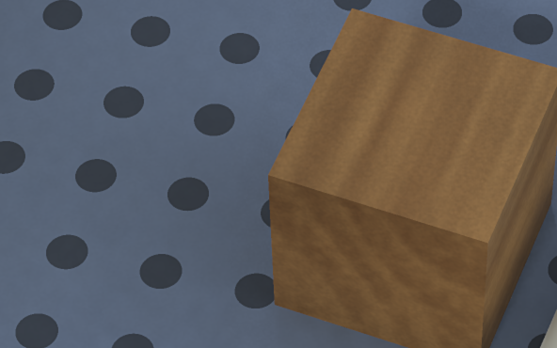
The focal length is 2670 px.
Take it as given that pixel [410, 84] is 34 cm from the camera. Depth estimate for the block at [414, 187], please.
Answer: Around 33 cm.
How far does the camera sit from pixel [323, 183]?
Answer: Around 33.1 cm.
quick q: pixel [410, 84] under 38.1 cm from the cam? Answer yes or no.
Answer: Yes.
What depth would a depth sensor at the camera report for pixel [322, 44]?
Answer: Around 38.2 cm.
